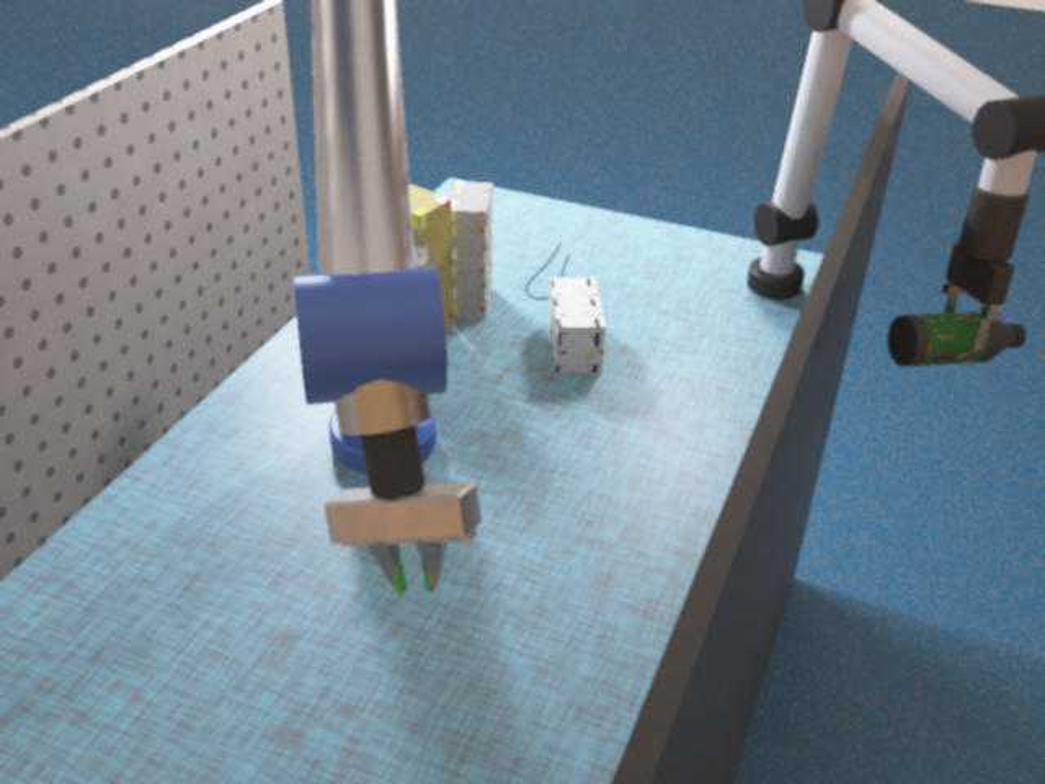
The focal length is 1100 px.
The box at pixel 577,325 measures 0.08 meters across.
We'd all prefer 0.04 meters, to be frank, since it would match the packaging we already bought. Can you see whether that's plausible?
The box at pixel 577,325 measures 0.08 meters across.
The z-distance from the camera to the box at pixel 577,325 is 1.45 meters.
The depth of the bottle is 1.28 meters.
